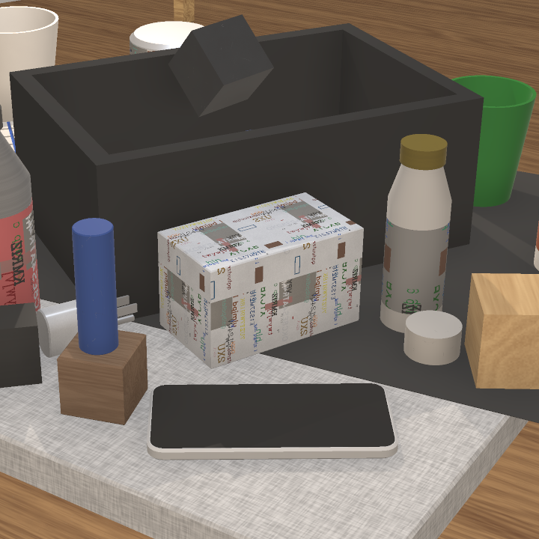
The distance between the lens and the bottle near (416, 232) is 33 inches.
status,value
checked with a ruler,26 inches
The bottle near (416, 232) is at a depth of 26 inches.
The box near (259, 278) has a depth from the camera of 26 inches.
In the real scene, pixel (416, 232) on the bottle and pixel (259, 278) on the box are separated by 3 inches, point to point.
